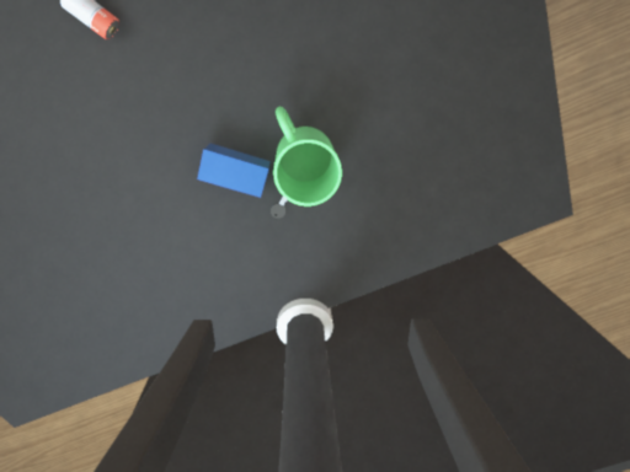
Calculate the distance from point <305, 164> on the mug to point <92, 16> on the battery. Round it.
A string stretched from point <305, 164> on the mug to point <92, 16> on the battery would measure 29 centimetres.
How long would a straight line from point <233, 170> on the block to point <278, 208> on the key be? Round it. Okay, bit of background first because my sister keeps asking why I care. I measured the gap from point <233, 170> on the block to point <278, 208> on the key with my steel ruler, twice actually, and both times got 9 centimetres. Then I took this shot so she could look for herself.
In the real scene, point <233, 170> on the block and point <278, 208> on the key are separated by 9 centimetres, point to point.
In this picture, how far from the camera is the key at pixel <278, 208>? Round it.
The key at pixel <278, 208> is at a depth of 52 centimetres.
